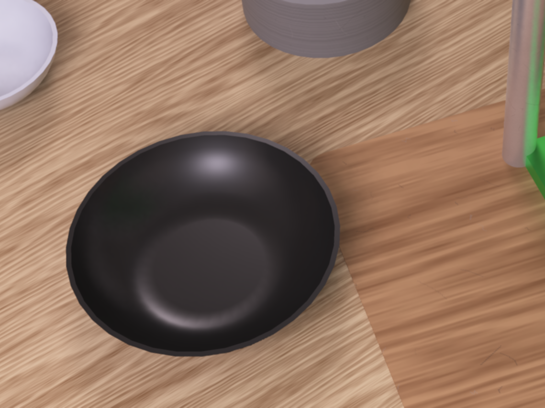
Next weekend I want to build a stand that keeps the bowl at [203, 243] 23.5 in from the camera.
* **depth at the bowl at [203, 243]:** 29.3 in.
